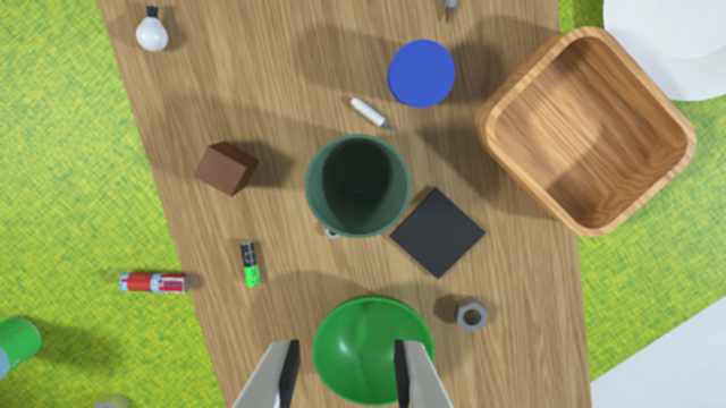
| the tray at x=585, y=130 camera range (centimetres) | 43.8 |
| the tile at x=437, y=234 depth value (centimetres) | 46.3 |
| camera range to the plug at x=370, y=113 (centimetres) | 43.2 |
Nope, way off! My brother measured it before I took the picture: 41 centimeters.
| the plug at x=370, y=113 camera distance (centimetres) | 41 |
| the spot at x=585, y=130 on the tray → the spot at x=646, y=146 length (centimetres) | 6.2 |
